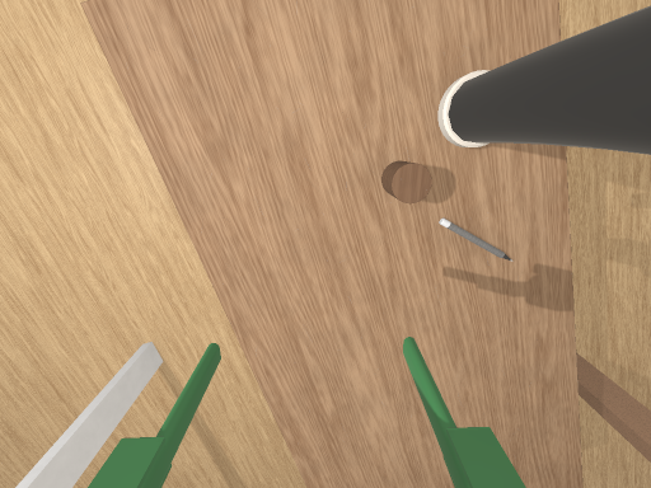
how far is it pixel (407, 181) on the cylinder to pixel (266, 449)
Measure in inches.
77.9 inches
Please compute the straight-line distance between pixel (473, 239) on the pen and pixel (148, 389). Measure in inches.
73 inches
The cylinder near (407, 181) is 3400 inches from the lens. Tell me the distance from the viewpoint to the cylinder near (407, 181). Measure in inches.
It looks closer to 14.1 inches, so I'd double-check that 3400 inches.
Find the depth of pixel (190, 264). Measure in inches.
55.6 inches
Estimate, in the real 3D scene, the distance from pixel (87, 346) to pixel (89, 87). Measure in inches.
48.5 inches
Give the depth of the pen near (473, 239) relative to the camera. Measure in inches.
17.2 inches
